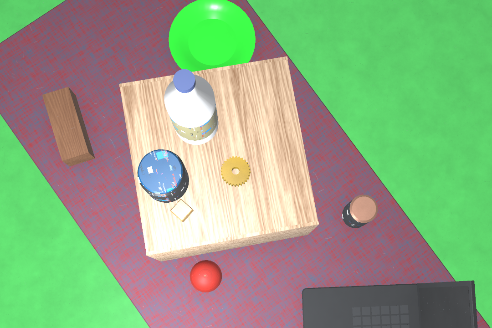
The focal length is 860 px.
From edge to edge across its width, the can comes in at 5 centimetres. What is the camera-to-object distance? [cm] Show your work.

Actual size = 5.0 cm (from the question)
Edges: (350, 201), (369, 222)
Size in the image = sqrt((369 - 350)^2 + (222 - 201)^2) = 28 px
Depth = focal length * actual size / size in the image = 860 * 5.0 / 28 = 153.6 cm
